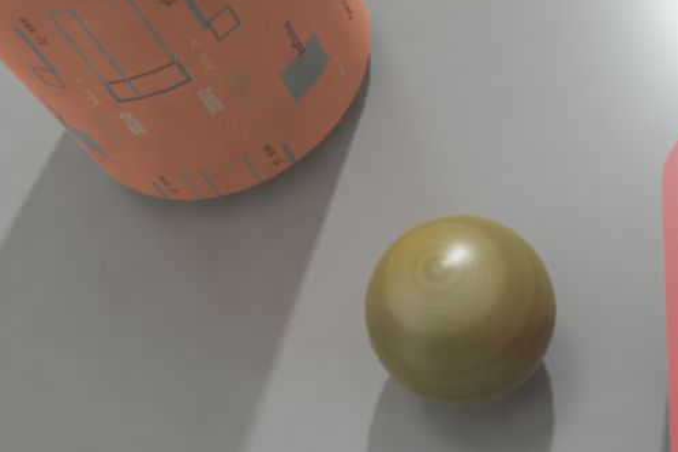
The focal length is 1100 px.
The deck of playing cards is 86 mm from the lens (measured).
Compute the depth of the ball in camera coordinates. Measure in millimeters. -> 209
